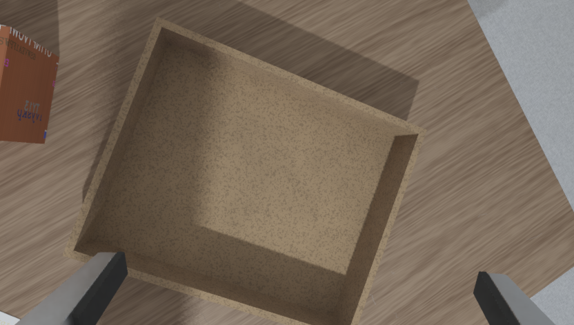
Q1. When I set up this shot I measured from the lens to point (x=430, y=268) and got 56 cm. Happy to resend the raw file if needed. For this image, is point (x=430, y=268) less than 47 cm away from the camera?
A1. No.

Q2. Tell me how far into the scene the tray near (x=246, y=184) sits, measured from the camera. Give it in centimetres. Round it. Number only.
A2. 51

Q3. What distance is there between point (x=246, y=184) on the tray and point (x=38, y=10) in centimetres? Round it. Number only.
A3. 32

